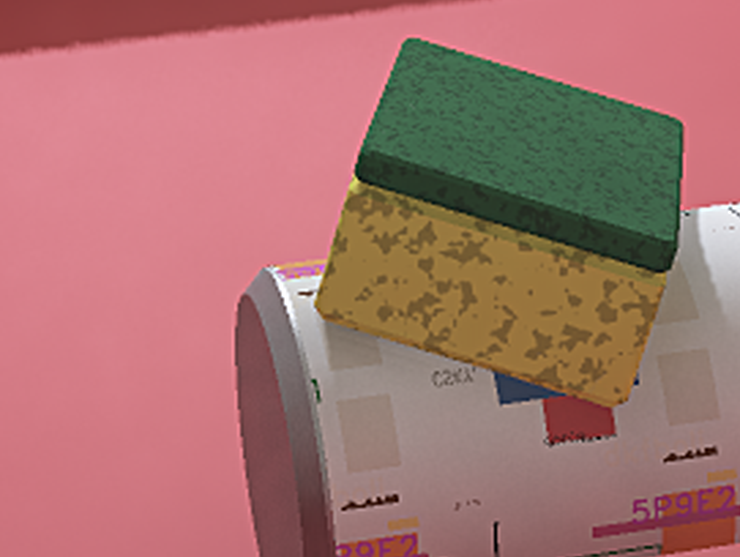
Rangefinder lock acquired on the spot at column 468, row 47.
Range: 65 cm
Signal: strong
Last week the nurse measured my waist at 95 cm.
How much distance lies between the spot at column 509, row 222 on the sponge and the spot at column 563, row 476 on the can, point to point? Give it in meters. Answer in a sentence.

Measured in 3D, the distance from the spot at column 509, row 222 on the sponge to the spot at column 563, row 476 on the can is 0.035 metres.

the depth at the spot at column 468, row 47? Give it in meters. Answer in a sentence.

The spot at column 468, row 47 sits 0.65 metres from the camera.

